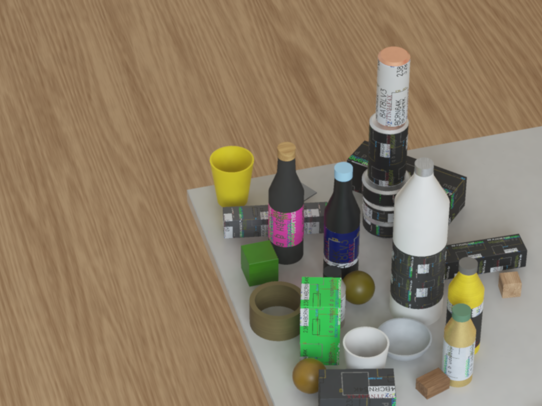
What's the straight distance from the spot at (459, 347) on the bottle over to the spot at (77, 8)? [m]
~2.77 m
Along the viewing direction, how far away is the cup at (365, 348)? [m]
~3.4 m
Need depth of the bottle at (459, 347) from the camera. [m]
~3.36 m
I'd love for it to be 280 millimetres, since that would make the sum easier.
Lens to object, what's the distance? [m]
~3.36 m
